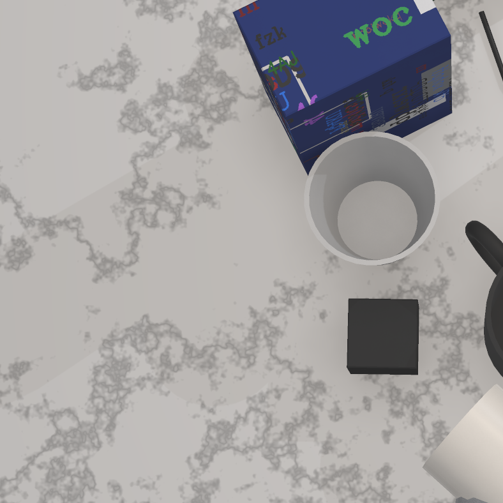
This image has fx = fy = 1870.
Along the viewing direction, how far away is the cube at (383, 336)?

~111.8 centimetres

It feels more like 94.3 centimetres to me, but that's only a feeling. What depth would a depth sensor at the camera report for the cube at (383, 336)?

~111.8 centimetres

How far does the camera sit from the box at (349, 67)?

~100.2 centimetres

